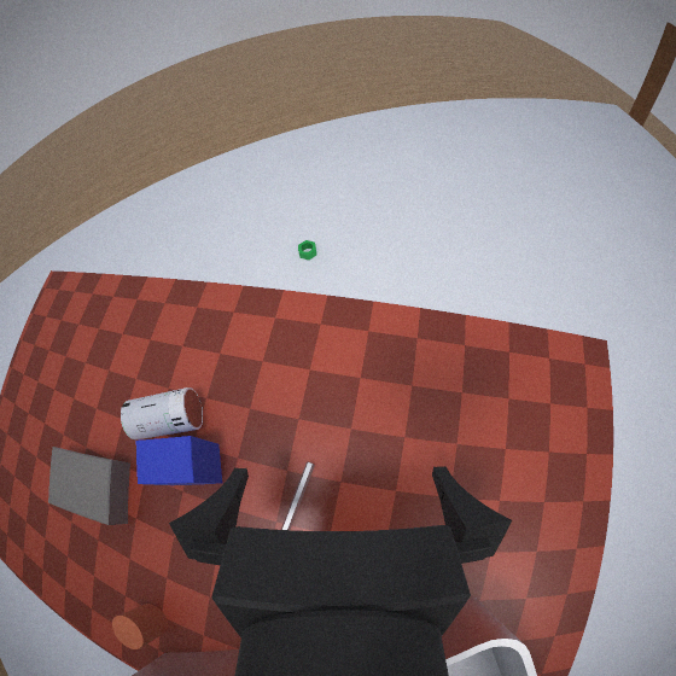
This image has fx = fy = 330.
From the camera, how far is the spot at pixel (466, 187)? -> I'd estimate 32.9 cm.
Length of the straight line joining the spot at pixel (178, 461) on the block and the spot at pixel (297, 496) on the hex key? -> That's roughly 8.5 cm.
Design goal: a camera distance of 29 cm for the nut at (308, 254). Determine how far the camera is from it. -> Roughly 29.3 cm.
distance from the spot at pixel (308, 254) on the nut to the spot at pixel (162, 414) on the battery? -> Around 18.3 cm.
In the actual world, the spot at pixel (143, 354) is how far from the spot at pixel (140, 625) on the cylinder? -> 23.6 cm or so.
